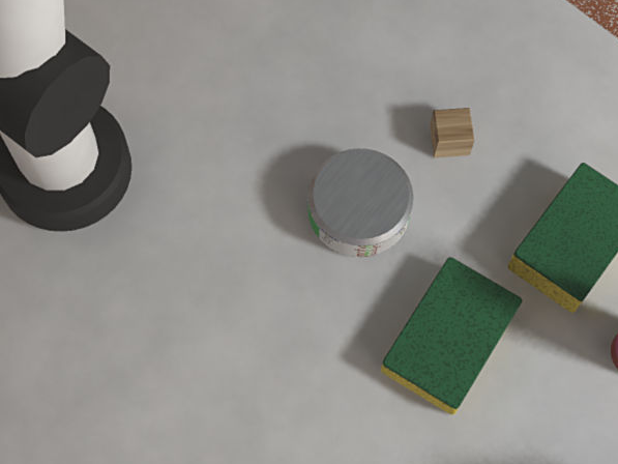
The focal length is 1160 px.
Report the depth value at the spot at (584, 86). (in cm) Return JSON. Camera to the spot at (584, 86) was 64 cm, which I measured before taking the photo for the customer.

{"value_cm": 64}

